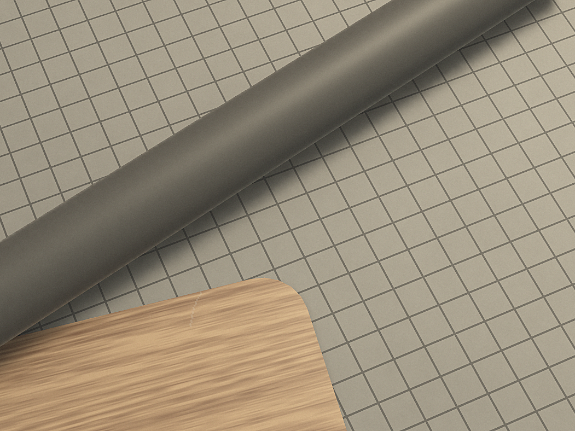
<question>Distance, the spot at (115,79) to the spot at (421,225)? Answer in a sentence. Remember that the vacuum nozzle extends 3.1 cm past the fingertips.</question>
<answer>The direct distance between the spot at (115,79) and the spot at (421,225) works out to 11 cm.</answer>
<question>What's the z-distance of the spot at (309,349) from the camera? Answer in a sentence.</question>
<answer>Along the camera's viewing axis, the spot at (309,349) is 33 cm out.</answer>
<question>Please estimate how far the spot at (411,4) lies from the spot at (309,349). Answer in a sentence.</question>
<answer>The direct distance between the spot at (411,4) and the spot at (309,349) works out to 11.3 cm.</answer>
